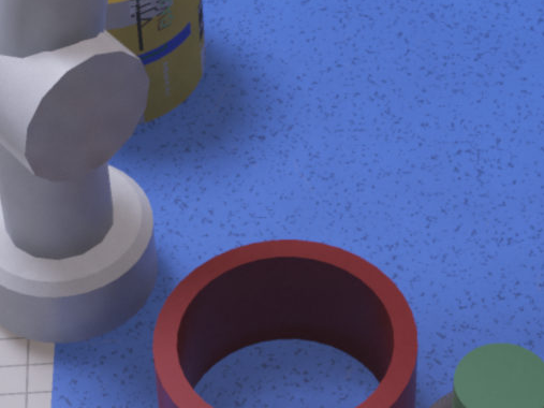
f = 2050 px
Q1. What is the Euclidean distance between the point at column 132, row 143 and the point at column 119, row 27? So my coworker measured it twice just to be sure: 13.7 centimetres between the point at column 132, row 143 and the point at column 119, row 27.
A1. 13.7 centimetres

